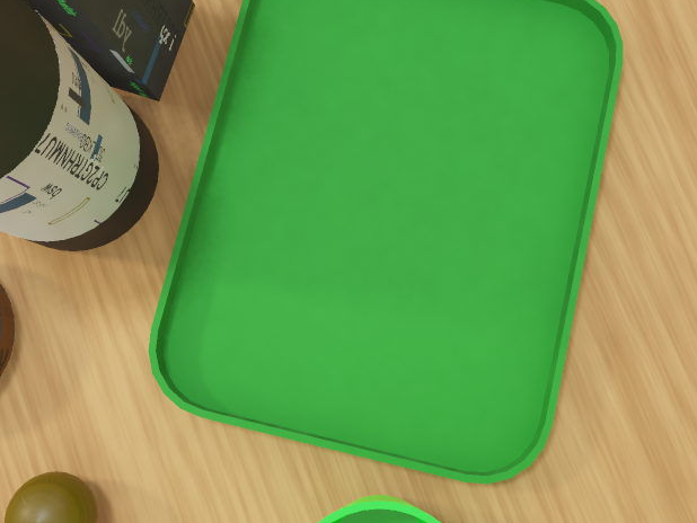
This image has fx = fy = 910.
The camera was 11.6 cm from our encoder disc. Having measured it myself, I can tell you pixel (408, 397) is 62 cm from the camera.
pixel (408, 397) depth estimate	62 cm
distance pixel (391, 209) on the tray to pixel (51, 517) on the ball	29.1 cm
